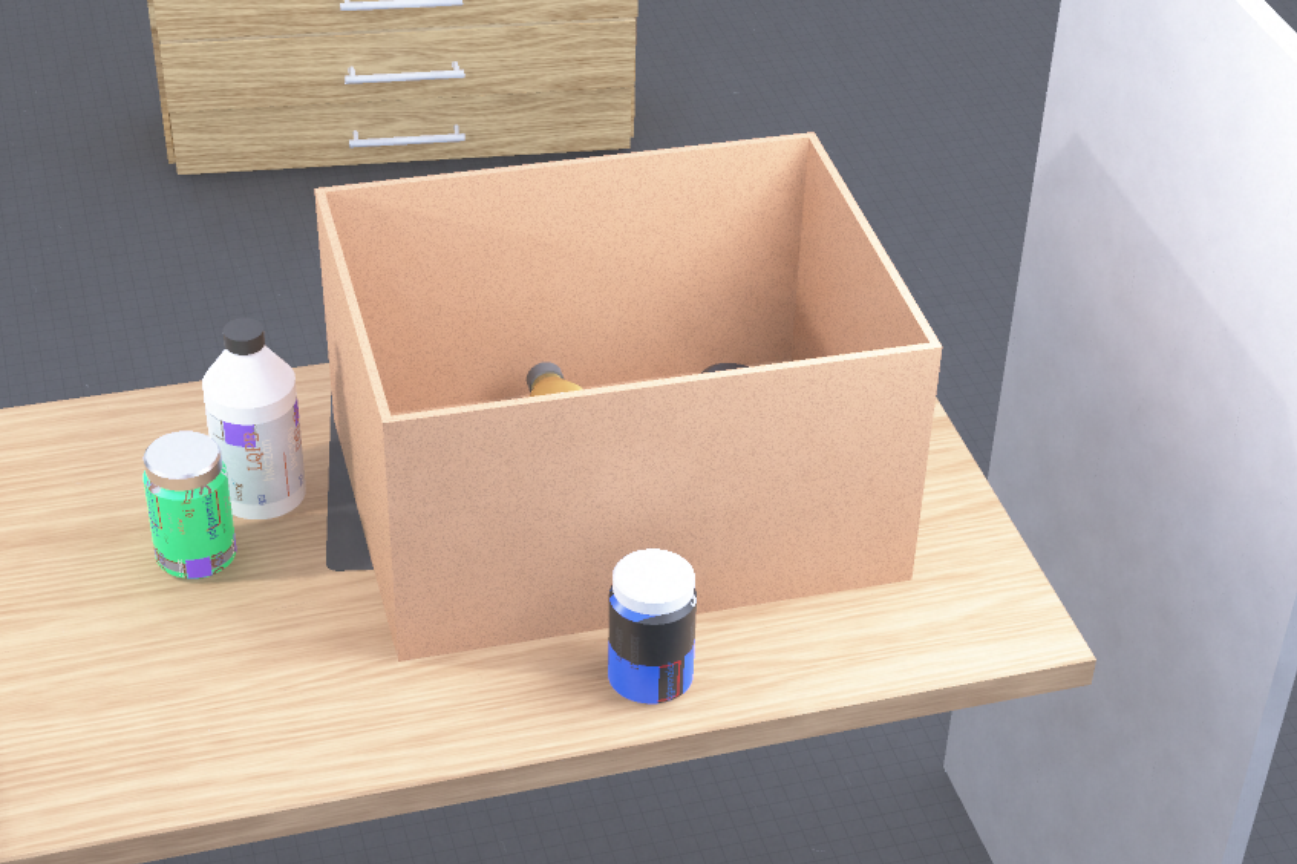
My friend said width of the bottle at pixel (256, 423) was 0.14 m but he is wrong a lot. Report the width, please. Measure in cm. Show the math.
Depth ≈ 178.2 cm
Edge pixels: (209, 424), (297, 413)
Size in pixels = sqrt((297 - 209)^2 + (424 - 413)^2) = 89 px
Focal length ≈ 2340 px
Physical size = depth * size in pixels / focal length = 178.2 * 89 / 2340 = 6.8 cm
